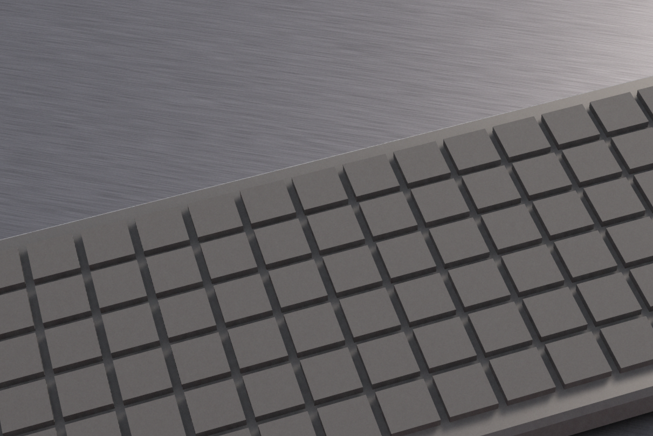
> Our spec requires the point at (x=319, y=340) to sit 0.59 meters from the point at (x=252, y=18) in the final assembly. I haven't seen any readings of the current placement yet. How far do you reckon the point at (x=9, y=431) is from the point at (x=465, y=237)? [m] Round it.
0.16
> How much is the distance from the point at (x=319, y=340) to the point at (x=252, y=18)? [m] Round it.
0.18
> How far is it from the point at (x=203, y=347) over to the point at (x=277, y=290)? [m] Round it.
0.03
